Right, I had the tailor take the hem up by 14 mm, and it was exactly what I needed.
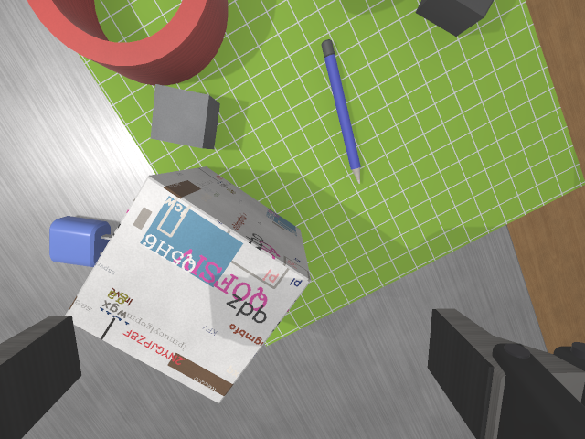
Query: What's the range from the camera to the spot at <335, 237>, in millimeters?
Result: Approximately 237 mm.
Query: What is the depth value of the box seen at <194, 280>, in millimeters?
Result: Approximately 137 mm.
